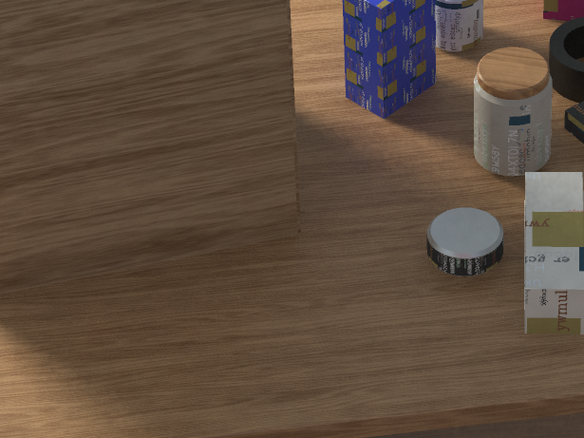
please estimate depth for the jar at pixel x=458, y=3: About 3.66 m.
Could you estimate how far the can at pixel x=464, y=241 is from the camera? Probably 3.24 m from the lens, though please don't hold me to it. About 3.4 m.
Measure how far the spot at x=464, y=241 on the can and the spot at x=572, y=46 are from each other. About 0.39 m.
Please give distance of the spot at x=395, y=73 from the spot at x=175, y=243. About 0.36 m.
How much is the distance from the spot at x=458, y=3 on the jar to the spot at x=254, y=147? About 0.41 m.
